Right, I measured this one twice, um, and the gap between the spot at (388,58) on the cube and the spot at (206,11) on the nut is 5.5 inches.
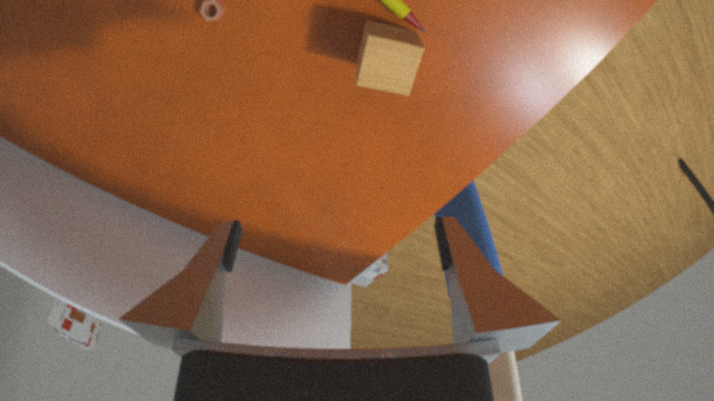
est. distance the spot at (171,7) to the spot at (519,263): 91.2 inches
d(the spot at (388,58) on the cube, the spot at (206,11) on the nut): 5.5 inches
